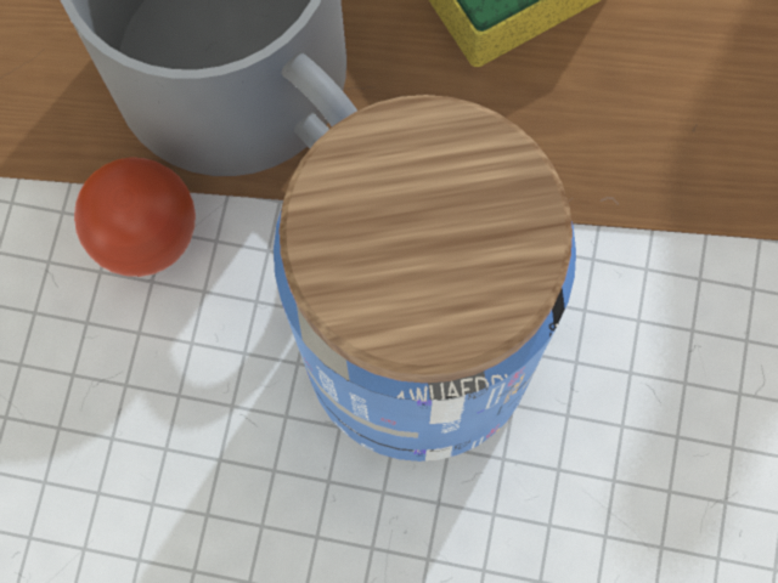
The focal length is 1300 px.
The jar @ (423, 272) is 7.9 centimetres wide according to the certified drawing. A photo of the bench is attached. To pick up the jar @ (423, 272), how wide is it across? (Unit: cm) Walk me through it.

Actual span = 7.9 cm, as given
Answer: 7.9 cm
